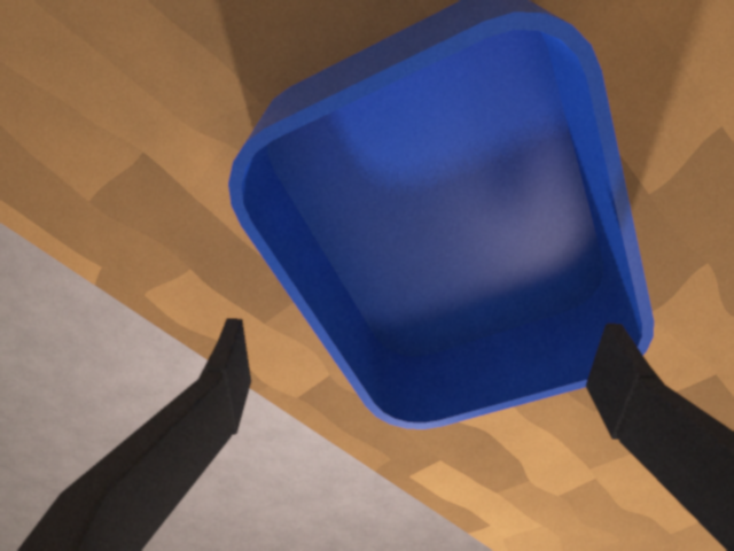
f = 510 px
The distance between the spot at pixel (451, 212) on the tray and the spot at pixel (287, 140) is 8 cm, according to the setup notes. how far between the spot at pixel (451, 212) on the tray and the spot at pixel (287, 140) I get 8 cm.
